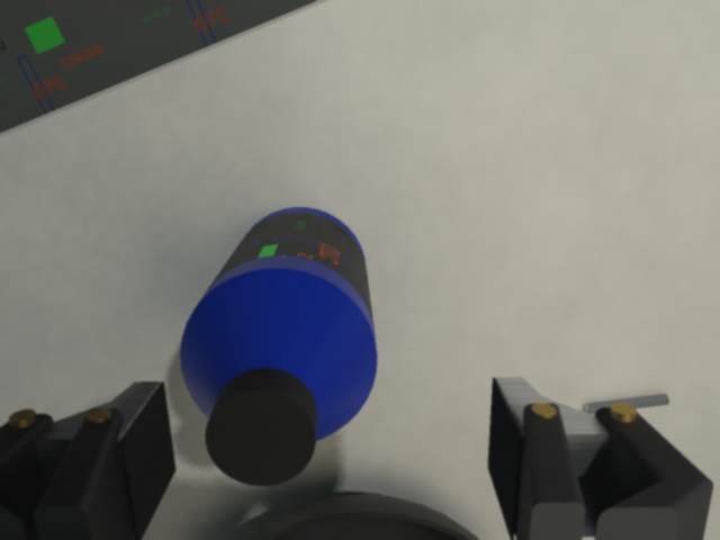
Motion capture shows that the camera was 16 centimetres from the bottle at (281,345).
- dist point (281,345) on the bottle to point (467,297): 14.8 centimetres
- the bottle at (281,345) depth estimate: 16 centimetres
